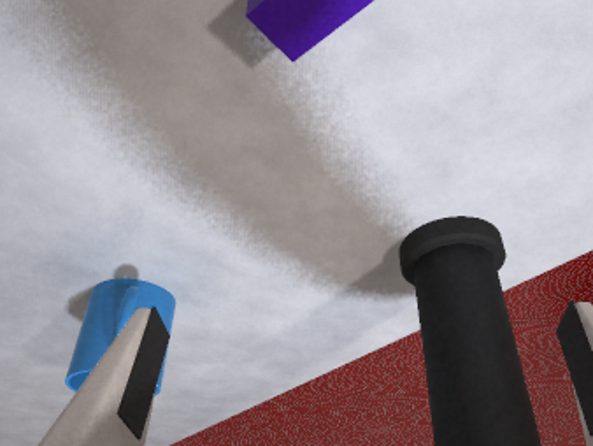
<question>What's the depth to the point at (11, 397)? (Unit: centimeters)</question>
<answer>Approx. 72.8 centimetres</answer>
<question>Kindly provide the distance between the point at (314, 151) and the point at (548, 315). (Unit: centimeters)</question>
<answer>Approx. 209 centimetres</answer>
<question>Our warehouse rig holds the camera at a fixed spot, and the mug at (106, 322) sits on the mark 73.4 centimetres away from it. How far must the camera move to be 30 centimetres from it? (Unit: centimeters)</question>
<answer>43.4 centimetres</answer>
